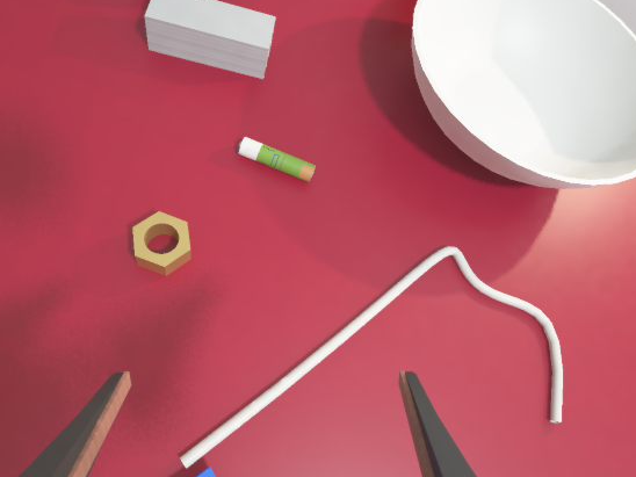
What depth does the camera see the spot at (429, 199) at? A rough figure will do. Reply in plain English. 29 cm from the camera.
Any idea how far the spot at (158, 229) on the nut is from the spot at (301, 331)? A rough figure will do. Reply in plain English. 9 cm
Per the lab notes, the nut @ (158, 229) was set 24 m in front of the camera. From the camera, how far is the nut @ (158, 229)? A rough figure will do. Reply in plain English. About 24 cm, going by the photo. Is 24 m a typo?
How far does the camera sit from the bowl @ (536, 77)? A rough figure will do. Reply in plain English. That's 35 cm.
